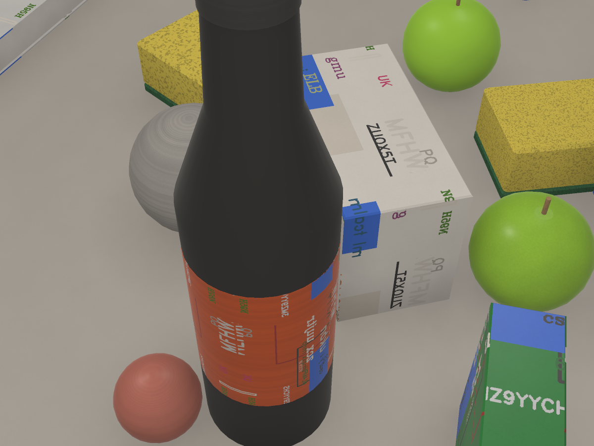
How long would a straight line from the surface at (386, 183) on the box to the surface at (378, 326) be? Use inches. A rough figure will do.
The distance is about 3 inches.
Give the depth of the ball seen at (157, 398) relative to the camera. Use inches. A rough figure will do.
Looks like 13 inches.
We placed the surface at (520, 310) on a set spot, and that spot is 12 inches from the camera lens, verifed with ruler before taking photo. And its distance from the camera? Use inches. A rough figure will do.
12 inches.
